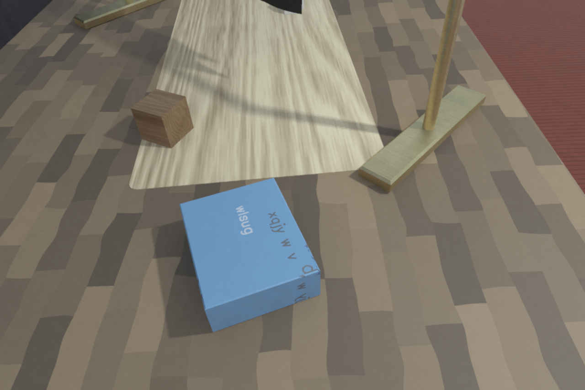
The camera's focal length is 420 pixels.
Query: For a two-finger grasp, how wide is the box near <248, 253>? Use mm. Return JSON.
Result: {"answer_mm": 69}
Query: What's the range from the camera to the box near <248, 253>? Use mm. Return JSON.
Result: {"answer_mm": 258}
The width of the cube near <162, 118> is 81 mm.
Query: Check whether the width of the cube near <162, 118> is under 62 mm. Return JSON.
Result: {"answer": false}
